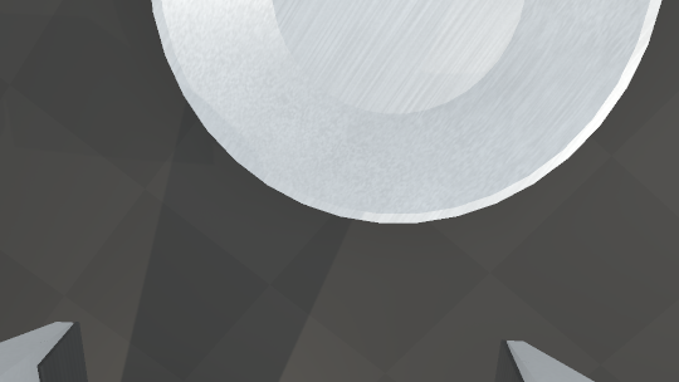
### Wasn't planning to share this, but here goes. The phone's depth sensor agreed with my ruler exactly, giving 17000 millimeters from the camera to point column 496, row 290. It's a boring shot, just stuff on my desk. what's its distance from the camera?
About 202 millimeters, going by the photo. Is 17000 millimeters a typo?

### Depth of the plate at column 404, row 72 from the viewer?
approx. 177 millimeters

